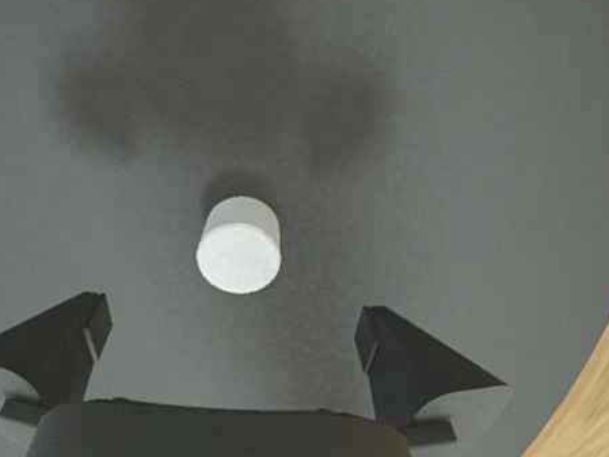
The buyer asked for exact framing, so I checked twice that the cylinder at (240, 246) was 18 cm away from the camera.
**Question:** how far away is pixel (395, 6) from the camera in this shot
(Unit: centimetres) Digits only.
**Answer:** 16

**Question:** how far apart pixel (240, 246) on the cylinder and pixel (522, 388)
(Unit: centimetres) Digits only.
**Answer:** 34

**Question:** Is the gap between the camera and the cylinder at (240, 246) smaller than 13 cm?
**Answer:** no

